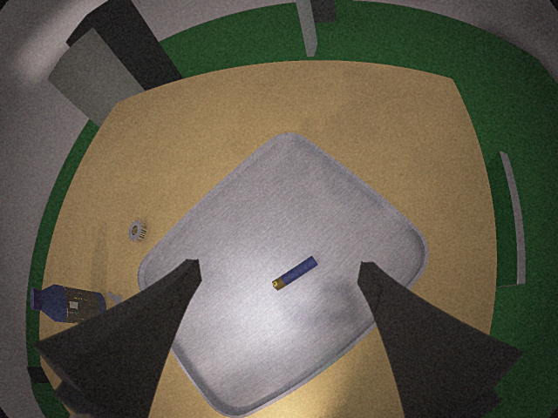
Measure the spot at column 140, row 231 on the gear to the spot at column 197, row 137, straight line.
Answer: 16.3 cm
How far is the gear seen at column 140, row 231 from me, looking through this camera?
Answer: 24.8 cm
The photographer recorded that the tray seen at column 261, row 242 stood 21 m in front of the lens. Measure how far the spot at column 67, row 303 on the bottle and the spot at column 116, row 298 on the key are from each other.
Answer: 8 cm
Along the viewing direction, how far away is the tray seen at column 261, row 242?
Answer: That 21 m doesn't fit this picture. I'd estimate 21 cm.
